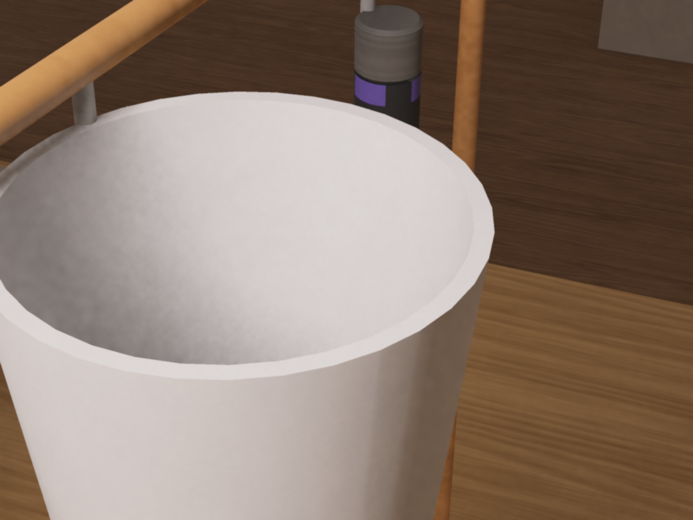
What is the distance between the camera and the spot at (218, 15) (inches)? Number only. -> 119.3
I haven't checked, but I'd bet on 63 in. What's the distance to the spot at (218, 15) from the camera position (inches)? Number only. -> 119.3
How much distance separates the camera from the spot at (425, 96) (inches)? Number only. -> 107.2
